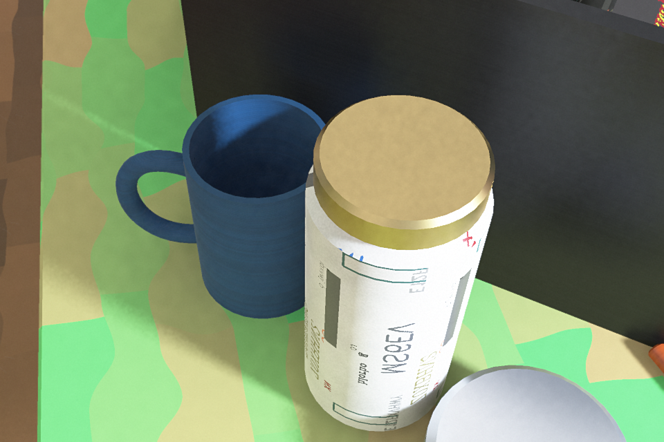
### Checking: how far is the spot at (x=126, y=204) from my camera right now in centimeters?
39.9 cm

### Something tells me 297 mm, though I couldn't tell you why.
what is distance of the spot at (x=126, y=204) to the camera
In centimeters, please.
39.9 cm

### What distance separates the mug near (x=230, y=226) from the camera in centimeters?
36 cm

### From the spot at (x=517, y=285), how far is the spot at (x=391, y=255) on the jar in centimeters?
16.7 cm

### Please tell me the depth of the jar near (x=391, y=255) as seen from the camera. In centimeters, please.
27.5 cm

